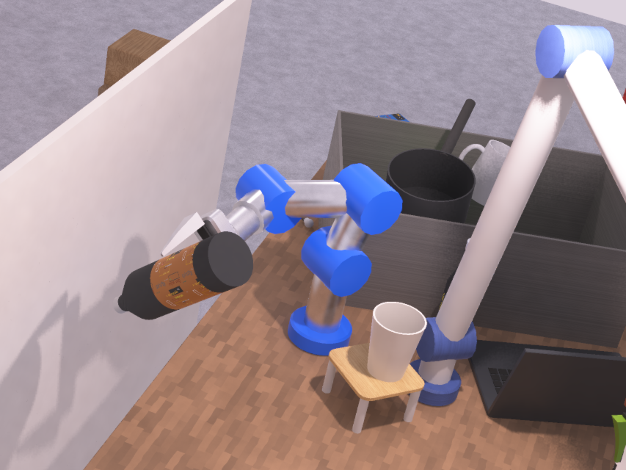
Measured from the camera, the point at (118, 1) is 5.79 m away.
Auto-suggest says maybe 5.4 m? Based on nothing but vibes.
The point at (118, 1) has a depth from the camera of 5.79 m.
